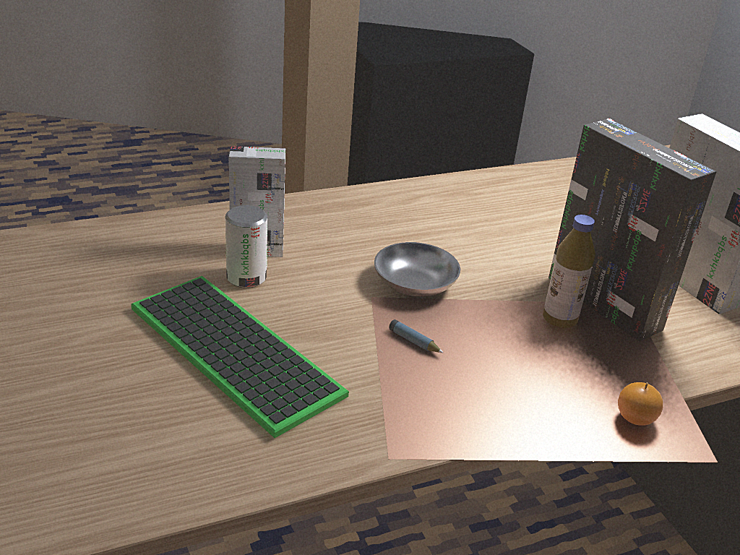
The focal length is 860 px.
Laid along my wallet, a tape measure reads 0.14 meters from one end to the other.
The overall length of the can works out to 0.13 meters.
